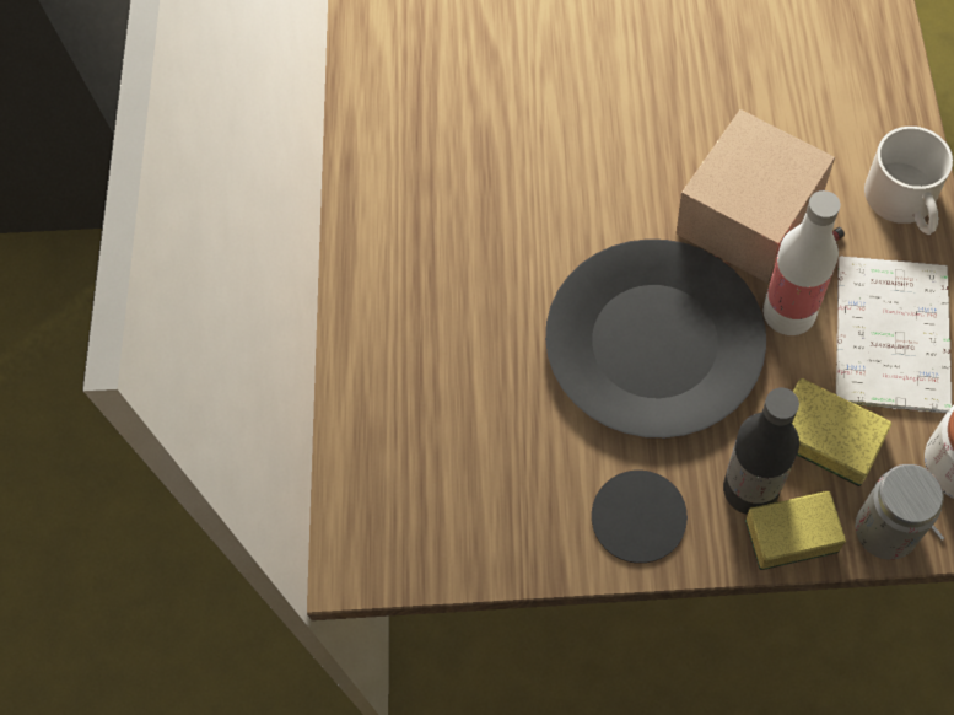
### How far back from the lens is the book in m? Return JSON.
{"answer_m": 1.43}

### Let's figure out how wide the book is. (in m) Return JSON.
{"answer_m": 0.12}

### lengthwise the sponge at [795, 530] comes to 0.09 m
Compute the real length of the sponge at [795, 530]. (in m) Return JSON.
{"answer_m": 0.09}

